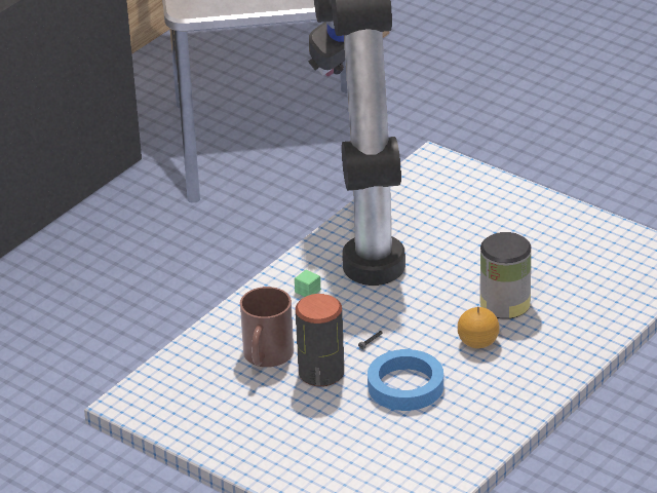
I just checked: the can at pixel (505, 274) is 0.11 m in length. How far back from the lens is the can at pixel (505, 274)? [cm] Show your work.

Physical size = 11.0 cm (your figure)
Endpoints: (506, 232), (506, 318)
Apparent size = 318 − 232 = 86 px
Focal length ≈ 2450 px
Distance from the camera = focal length × physical size ÷ apparent size = 2450 × 11.0 ÷ 86 = 313.4 cm
